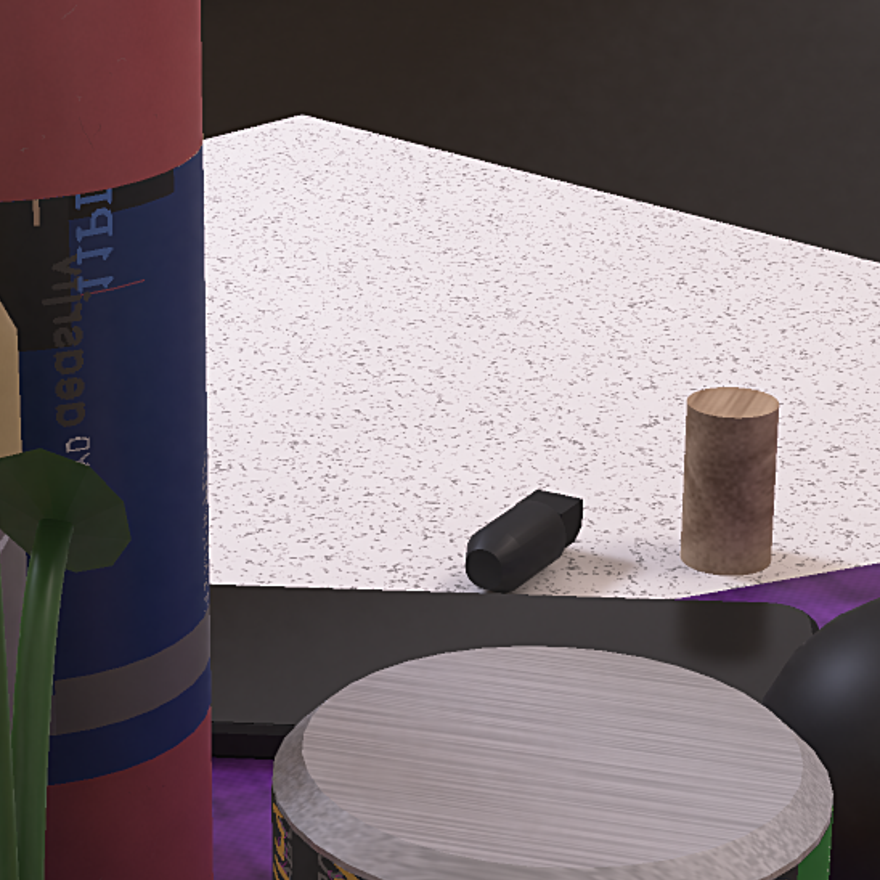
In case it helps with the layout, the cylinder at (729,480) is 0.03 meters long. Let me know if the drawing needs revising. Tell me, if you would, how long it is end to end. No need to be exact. 0.03 meters
